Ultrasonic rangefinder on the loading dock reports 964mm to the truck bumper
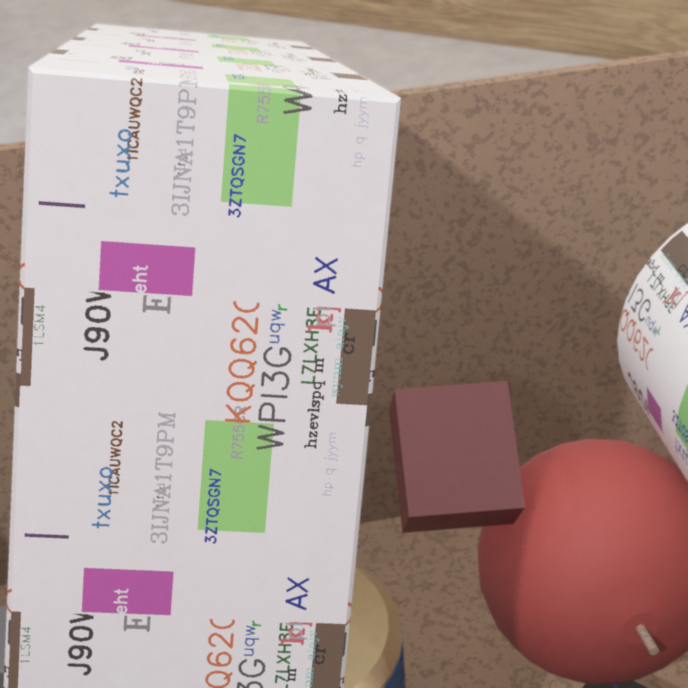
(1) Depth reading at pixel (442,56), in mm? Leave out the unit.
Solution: 3243
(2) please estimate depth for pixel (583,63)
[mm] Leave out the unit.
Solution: 3152
